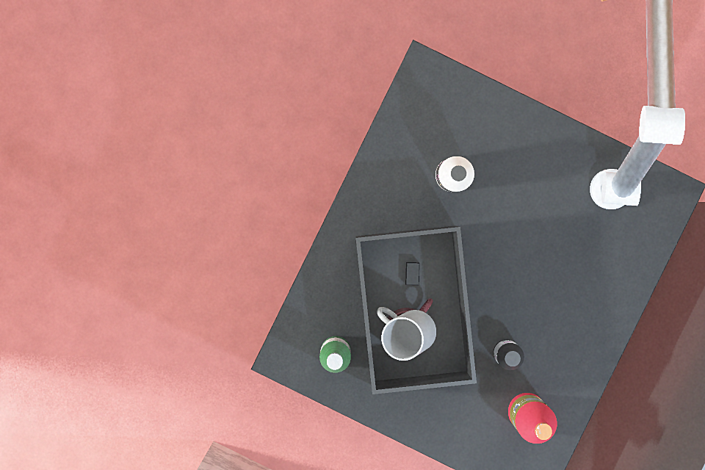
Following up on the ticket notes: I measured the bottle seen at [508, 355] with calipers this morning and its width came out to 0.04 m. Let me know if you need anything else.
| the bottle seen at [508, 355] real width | 0.04 m |
